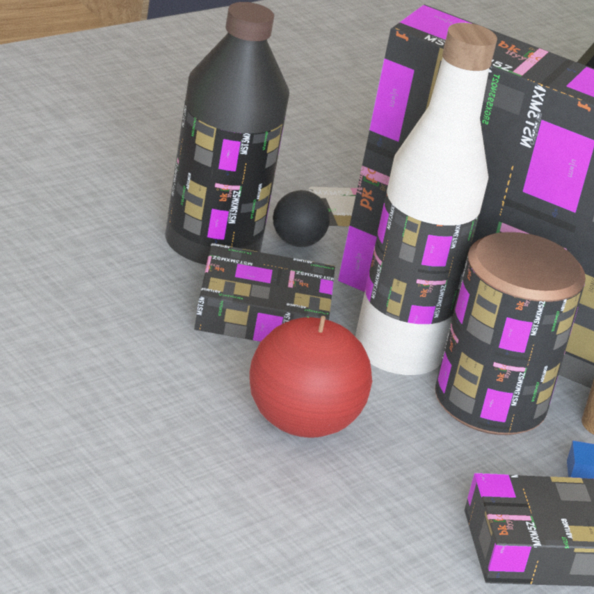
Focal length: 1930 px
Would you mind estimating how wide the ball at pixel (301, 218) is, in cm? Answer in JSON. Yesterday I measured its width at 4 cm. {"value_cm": 4}
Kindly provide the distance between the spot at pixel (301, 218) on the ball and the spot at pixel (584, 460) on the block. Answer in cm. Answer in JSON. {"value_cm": 29}
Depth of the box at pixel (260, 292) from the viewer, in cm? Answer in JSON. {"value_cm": 128}
